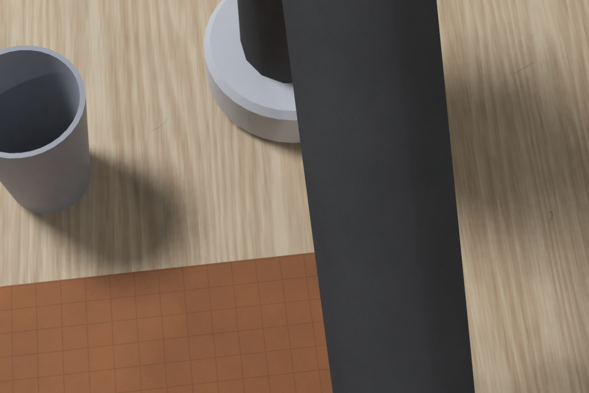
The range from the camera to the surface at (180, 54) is 77.3 centimeters.
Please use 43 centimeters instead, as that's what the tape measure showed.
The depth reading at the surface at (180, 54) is 43 centimeters.
